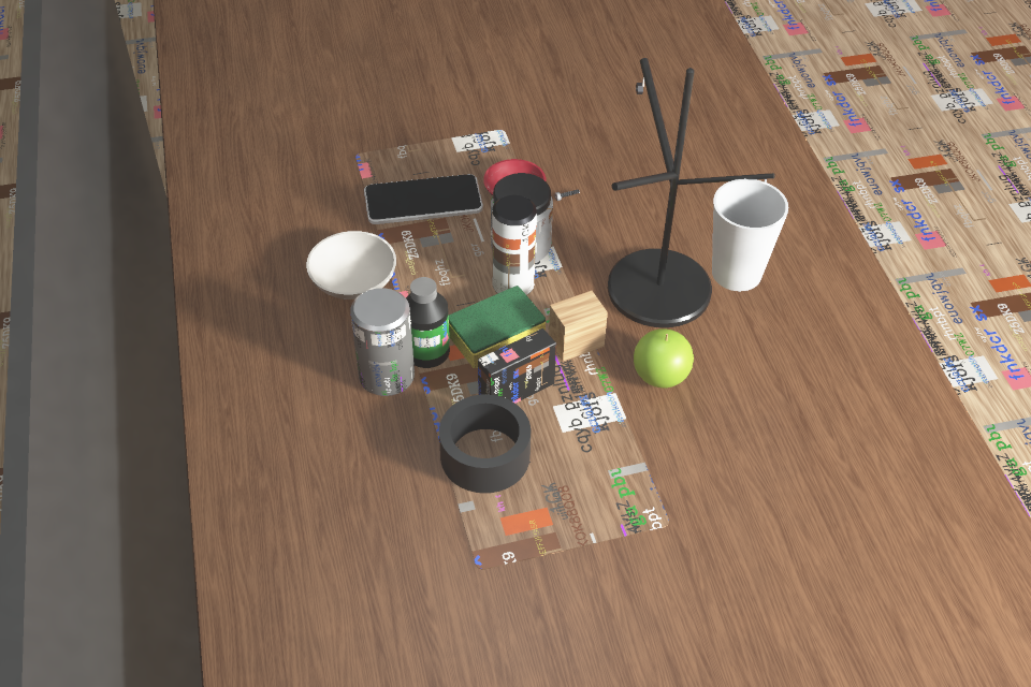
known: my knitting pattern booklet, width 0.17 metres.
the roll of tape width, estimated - 0.1 metres.
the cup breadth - 0.07 metres.
